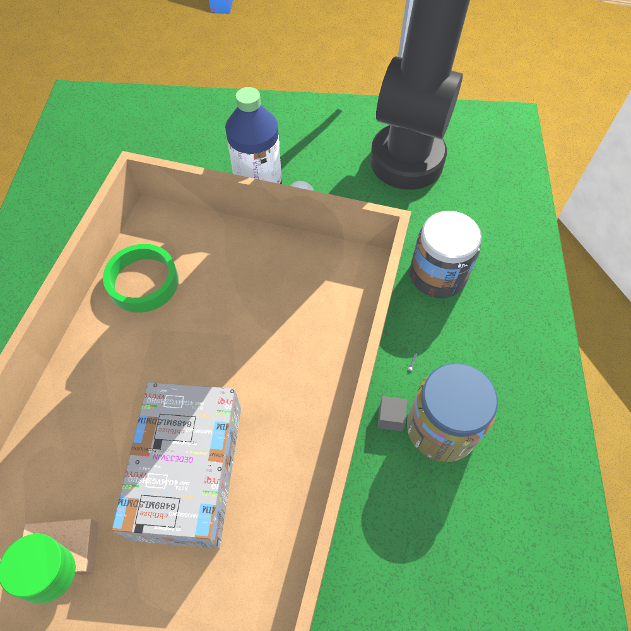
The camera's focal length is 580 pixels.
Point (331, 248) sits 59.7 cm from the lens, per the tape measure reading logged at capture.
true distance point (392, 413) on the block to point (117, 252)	31.1 cm
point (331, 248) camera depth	59.7 cm
